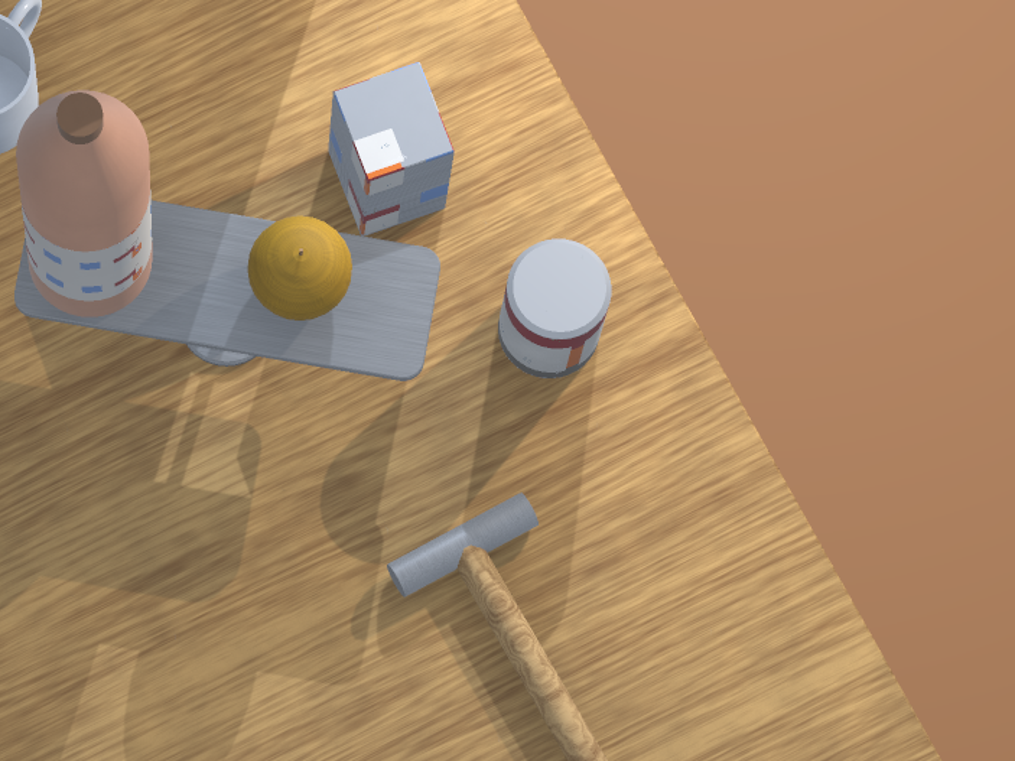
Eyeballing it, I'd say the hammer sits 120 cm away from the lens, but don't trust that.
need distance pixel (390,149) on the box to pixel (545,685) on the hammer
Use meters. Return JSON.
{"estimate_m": 0.39}
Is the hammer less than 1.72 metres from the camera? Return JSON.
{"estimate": false}
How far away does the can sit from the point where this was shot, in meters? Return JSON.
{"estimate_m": 3.35}
